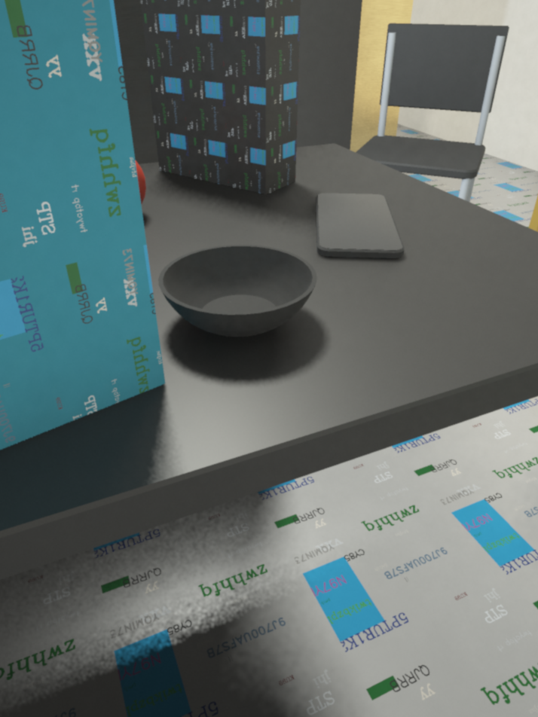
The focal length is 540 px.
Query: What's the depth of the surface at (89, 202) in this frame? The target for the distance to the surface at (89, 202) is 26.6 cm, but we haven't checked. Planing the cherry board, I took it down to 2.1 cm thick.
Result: It's 23.9 cm away.
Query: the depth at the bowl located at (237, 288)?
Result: It's about 40.1 cm away.
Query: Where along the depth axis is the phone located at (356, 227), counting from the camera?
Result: Estimated at 50.2 cm.
